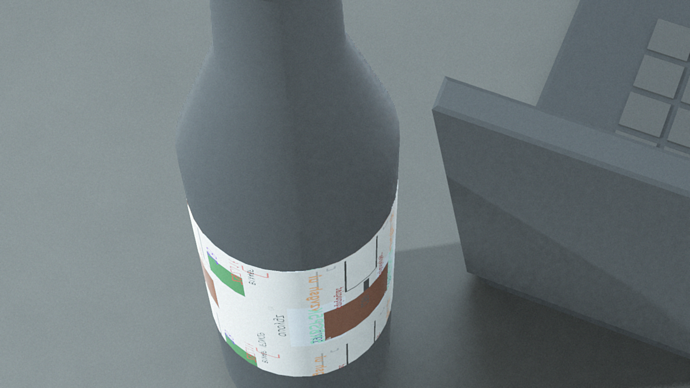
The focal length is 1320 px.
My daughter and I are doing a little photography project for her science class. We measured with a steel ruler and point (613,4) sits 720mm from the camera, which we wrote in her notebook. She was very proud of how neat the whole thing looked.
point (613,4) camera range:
720mm
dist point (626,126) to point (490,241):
167mm
